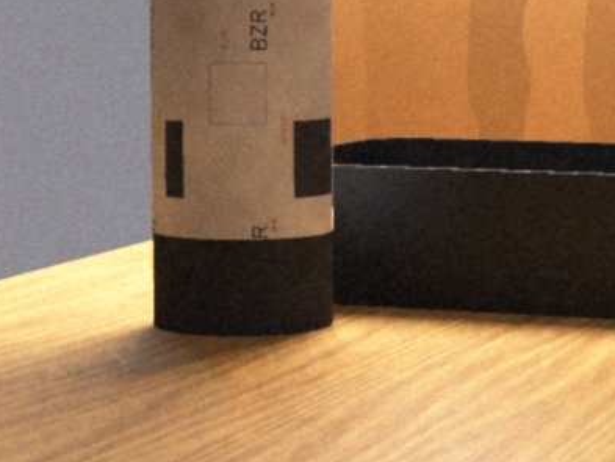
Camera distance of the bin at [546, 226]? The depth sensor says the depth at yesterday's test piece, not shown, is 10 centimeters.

110.7 centimeters

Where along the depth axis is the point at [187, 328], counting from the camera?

106.2 centimeters

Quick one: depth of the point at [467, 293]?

112.4 centimeters

